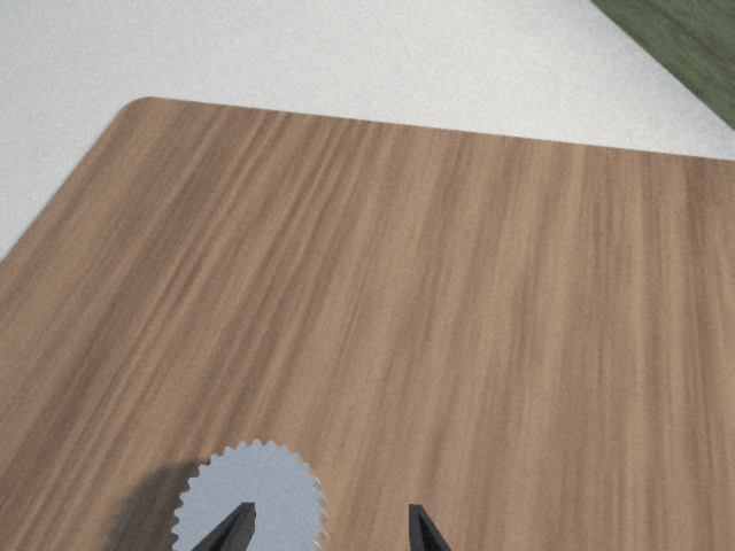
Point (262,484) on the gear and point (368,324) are 3 inches apart.
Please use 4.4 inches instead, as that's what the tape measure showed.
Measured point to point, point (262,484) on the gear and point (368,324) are 4.4 inches apart.
